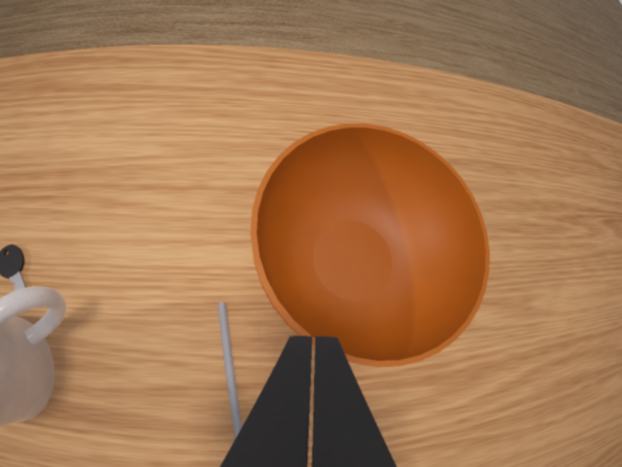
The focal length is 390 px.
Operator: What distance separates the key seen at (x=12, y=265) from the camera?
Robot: around 19.6 centimetres
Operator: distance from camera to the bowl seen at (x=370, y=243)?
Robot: around 25.1 centimetres
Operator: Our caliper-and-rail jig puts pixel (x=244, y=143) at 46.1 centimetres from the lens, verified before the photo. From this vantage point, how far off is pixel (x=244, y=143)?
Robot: 46.1 centimetres
